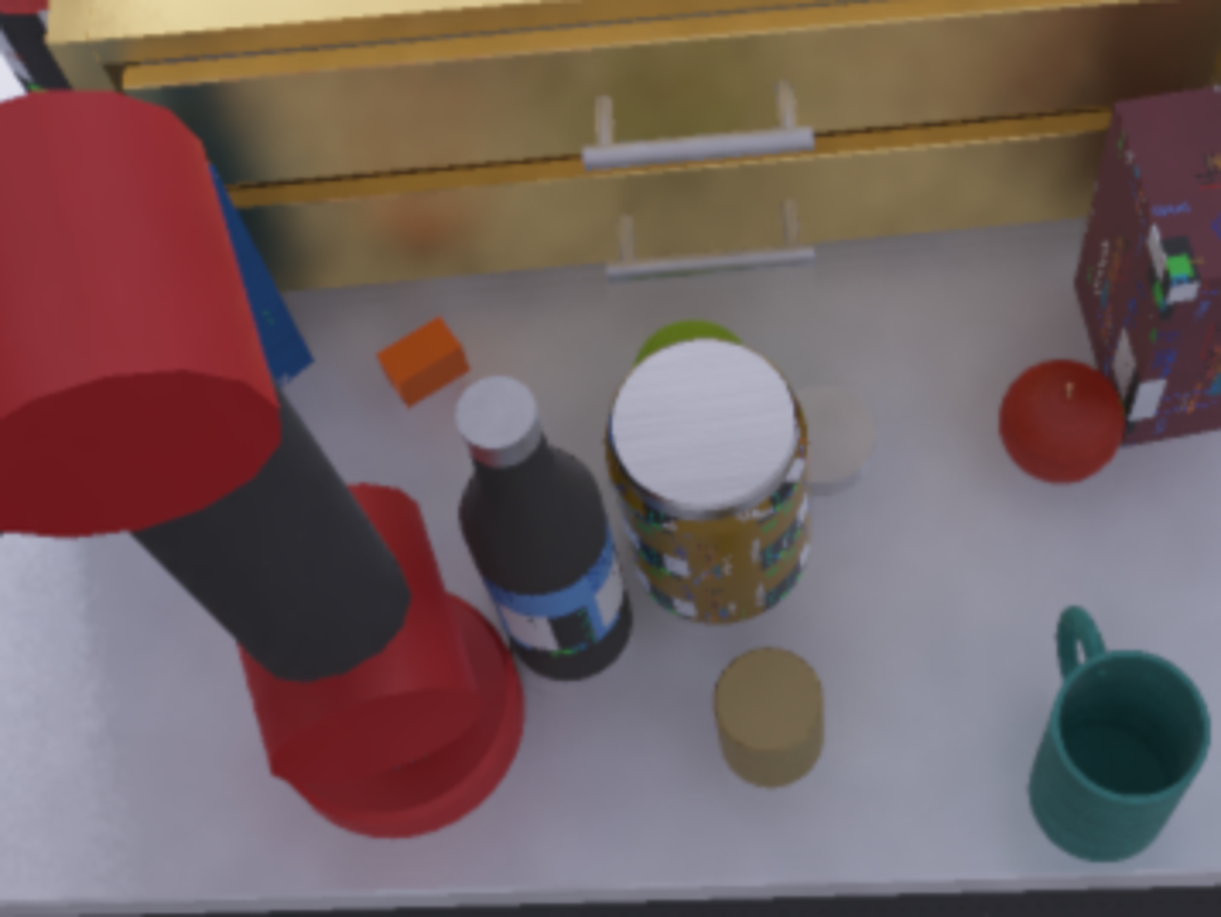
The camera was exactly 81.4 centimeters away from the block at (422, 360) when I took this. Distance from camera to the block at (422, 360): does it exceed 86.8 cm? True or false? False.
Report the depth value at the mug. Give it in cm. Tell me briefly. Depth: 76.4 cm.
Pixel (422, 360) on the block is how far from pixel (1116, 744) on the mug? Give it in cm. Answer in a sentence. It comes to 32.7 cm.
